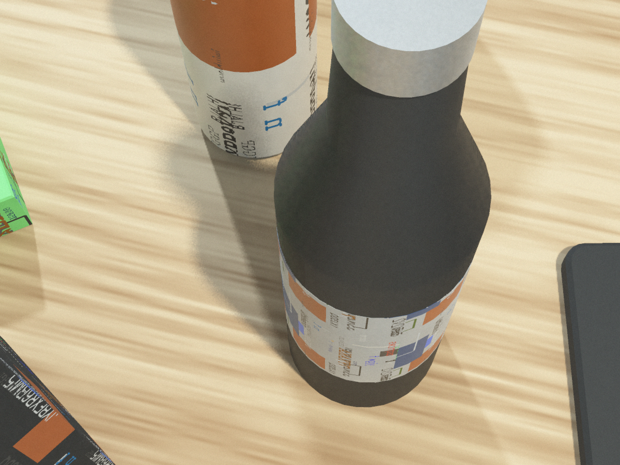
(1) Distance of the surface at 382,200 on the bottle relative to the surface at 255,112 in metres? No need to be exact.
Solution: 0.16
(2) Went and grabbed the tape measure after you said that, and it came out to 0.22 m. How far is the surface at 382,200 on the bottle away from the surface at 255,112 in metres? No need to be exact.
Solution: 0.22
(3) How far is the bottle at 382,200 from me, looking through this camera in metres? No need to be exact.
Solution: 0.33
